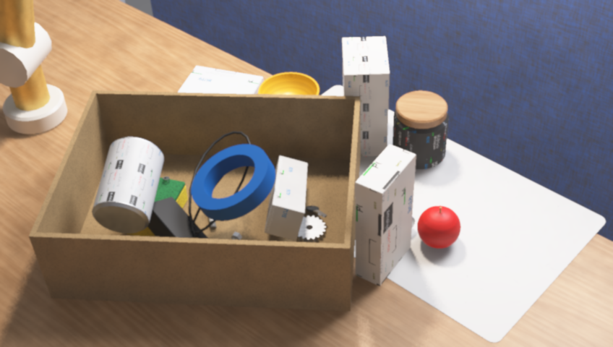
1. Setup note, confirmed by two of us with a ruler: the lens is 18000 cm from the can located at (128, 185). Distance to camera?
That 18000 cm doesn't fit this picture. I'd estimate 112.8 cm.
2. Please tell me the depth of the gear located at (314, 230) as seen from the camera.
123.5 cm
